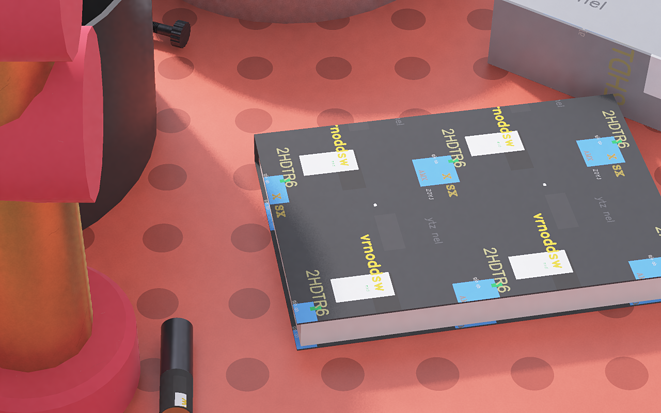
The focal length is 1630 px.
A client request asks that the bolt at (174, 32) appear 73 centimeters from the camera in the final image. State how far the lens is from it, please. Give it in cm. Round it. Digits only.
87
